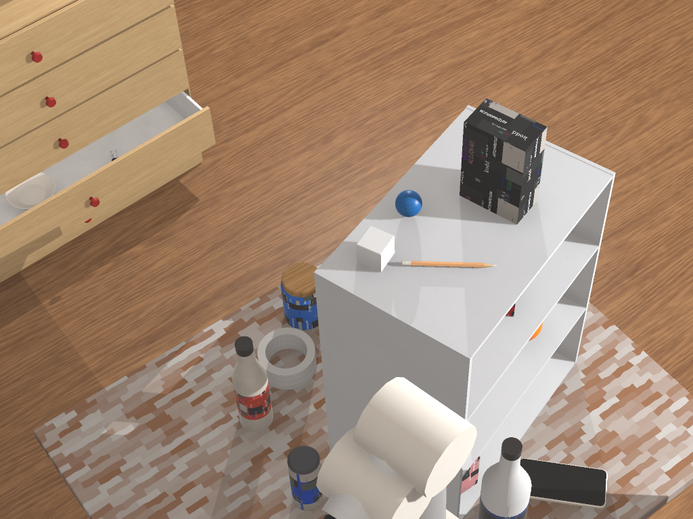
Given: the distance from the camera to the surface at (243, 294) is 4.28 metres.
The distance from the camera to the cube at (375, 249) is 2.1 metres.
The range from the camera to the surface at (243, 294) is 4.28 metres.
